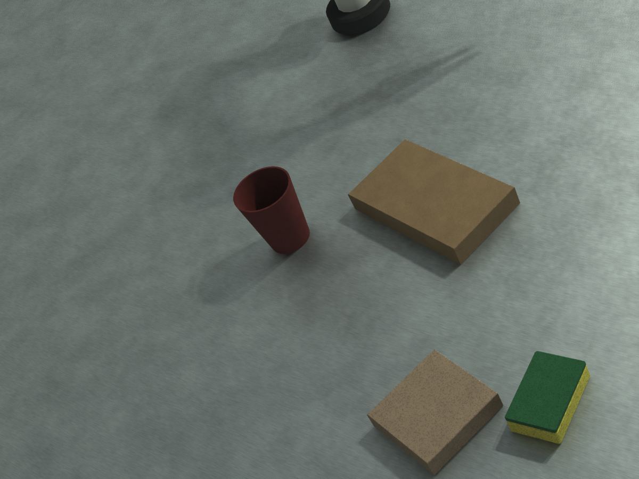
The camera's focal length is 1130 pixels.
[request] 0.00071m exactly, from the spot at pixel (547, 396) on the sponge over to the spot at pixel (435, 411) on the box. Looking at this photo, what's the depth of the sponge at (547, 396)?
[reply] around 1.33m
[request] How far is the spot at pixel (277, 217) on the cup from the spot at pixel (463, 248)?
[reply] around 0.28m
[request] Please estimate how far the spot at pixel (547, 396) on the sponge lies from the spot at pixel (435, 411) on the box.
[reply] It looks closer to 0.14m, so I'd double-check that 0.00071m.
